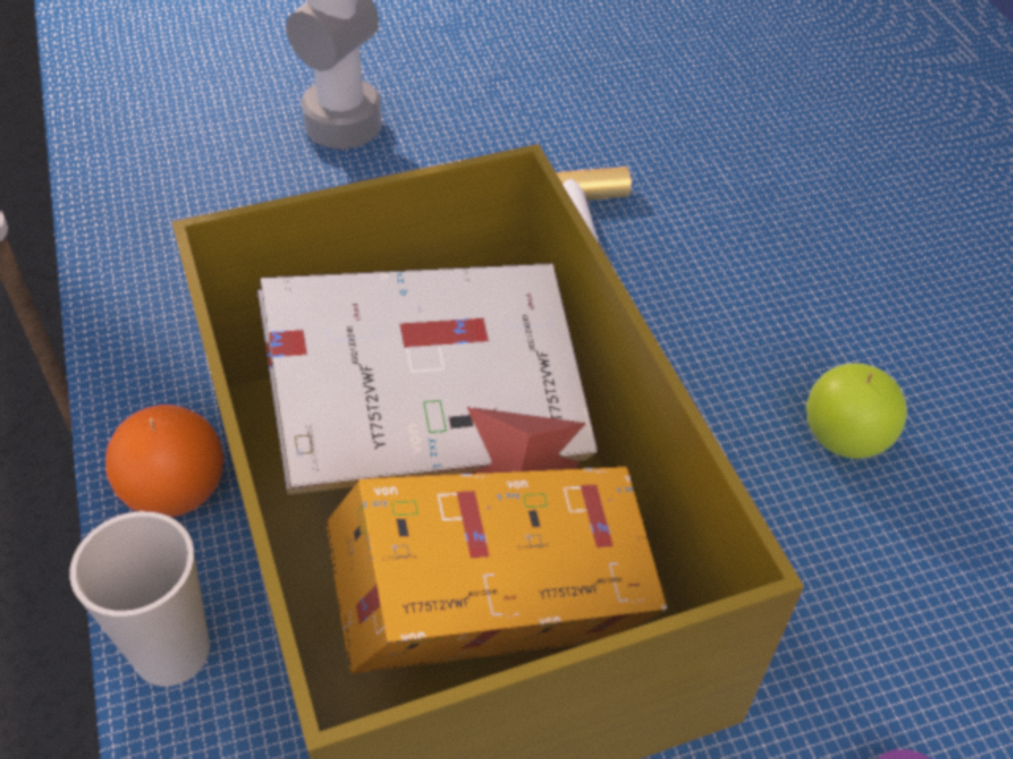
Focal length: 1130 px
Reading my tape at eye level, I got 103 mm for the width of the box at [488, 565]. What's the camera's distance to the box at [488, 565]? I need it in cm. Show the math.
Physical size: about 10.3 cm (from the question)
Endpoints: (484, 474), (507, 652)
Size in the image = sqrt((507 - 484)^2 + (652 - 474)^2) = 179 px
Distance = focal length * physical size / size in the image = 1130 * 10.3 / 179 = 65.0 cm
